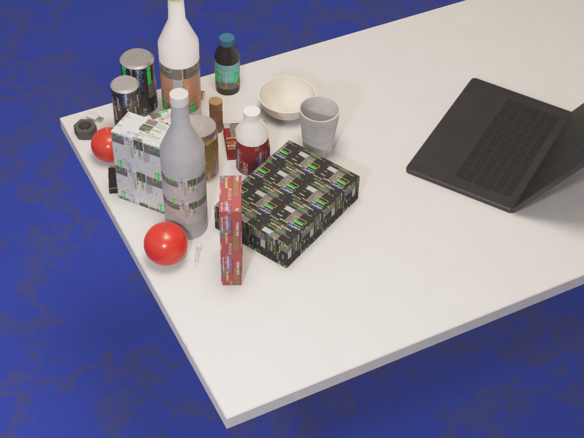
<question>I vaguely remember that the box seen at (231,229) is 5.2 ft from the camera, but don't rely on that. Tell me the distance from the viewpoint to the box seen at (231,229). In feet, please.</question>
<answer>6 ft</answer>
